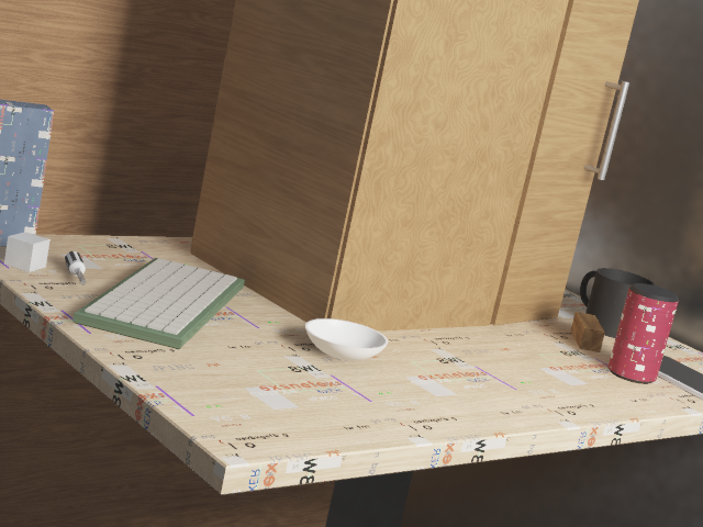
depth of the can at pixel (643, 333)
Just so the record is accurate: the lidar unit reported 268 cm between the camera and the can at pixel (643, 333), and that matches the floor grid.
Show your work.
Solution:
Depth ~ 268.0 cm (your figure)
There's nothing to calculate: the depth is 268.0 cm.
